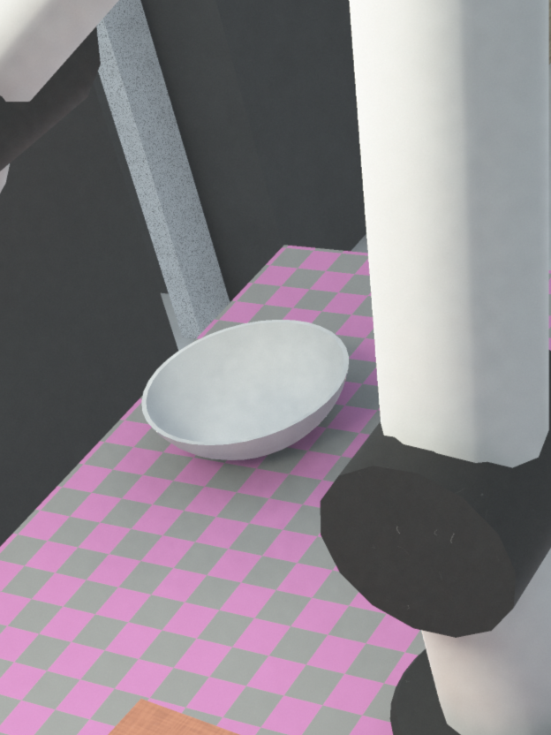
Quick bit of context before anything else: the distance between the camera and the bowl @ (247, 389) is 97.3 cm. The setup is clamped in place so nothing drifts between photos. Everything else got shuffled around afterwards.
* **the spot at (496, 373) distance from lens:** 58.8 cm
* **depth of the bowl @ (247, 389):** 97.3 cm
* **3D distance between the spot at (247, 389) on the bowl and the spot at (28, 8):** 44.1 cm
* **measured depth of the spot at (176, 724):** 77.8 cm
